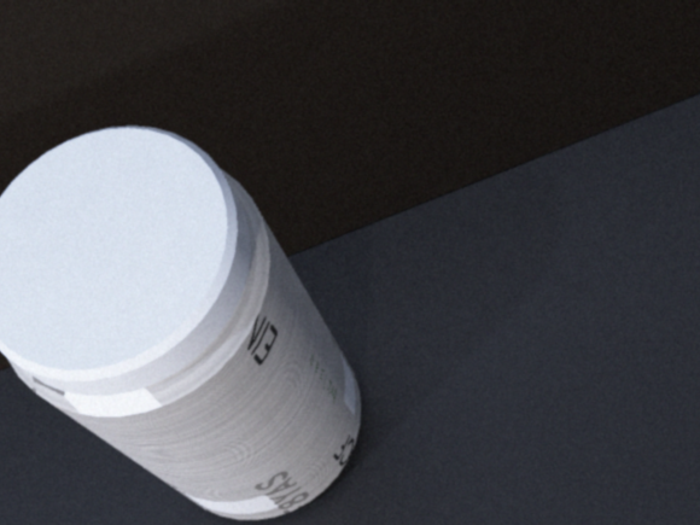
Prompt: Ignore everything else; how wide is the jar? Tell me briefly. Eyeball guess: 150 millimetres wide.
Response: The width of the jar is 71 millimetres.

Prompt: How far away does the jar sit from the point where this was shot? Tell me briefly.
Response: Seen from the camera, the jar lies at a depth of 251 millimetres.

